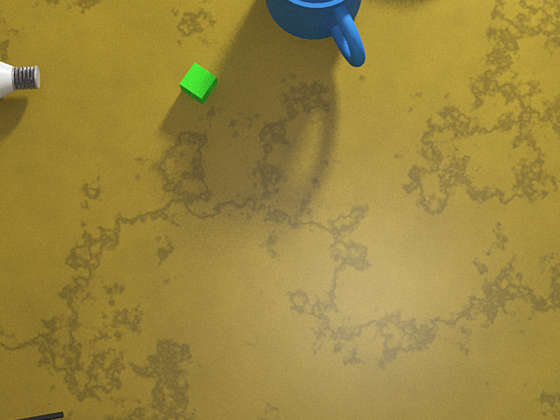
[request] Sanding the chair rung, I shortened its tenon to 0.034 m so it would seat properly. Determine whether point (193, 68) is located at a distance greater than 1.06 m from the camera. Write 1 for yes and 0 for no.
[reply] 0
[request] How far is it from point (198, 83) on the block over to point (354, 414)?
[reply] 0.249 m
